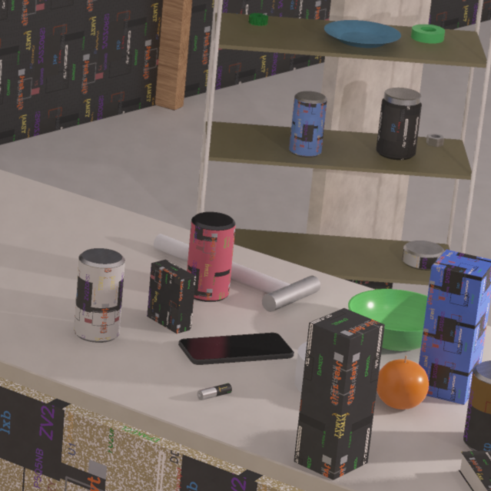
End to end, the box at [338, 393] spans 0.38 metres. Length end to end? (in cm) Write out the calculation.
Actual size = 38.0 cm (given)
So the length is 38.0 cm.
